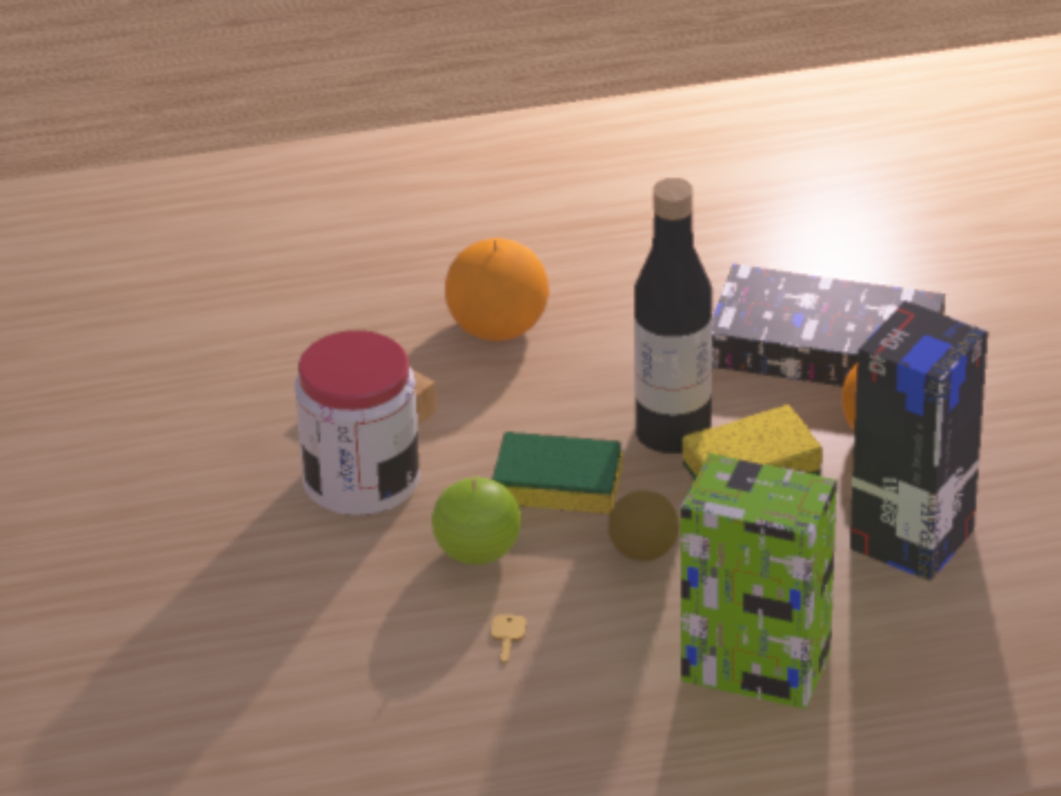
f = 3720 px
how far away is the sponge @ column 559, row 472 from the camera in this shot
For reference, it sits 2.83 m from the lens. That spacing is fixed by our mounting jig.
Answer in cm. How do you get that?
Distance = 283.0 cm (as stated)
So the depth is 283.0 cm.
